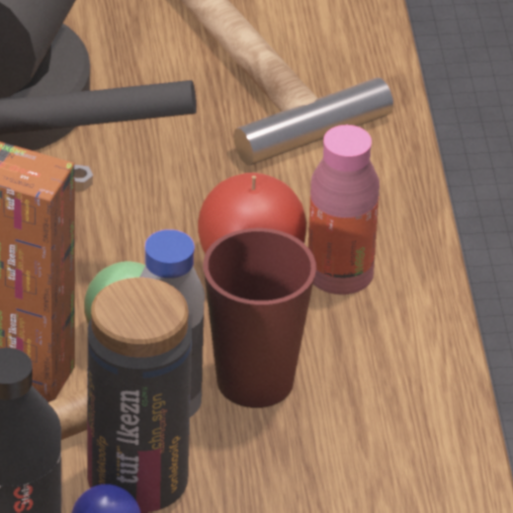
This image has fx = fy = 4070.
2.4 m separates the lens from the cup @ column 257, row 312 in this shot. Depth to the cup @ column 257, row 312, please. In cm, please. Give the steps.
Distance from the camera ≈ 240.0 cm (from the question)
Answer: 240.0 cm
